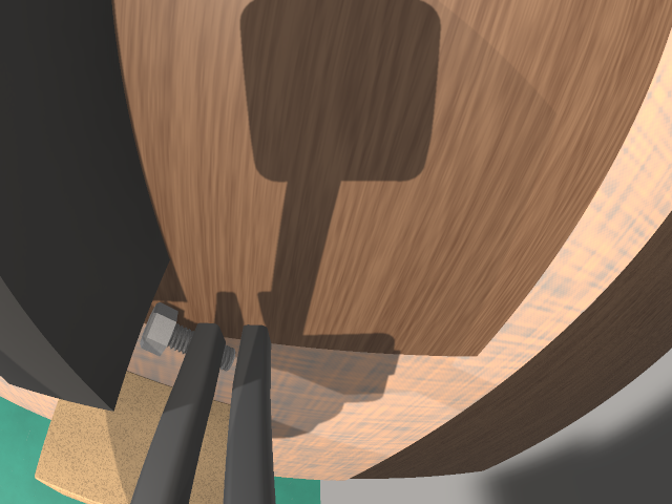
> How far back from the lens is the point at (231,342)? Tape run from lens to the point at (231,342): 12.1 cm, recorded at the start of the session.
That's 12.1 cm.
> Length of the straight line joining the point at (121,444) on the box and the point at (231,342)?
7.3 cm
